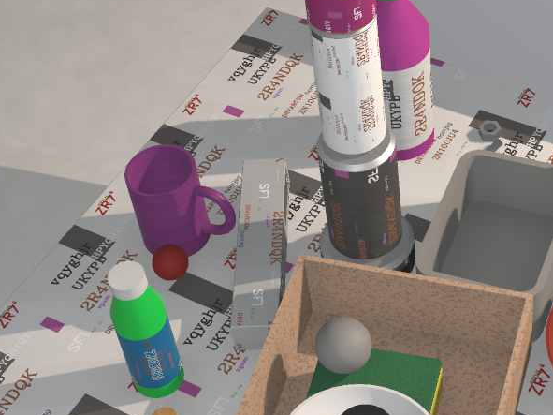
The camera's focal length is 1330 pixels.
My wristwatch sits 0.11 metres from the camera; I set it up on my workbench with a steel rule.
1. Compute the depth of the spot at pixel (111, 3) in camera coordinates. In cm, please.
~254.6 cm
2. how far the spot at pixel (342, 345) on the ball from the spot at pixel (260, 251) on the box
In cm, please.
~17.2 cm
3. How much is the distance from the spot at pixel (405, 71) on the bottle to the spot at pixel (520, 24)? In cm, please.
~40.6 cm
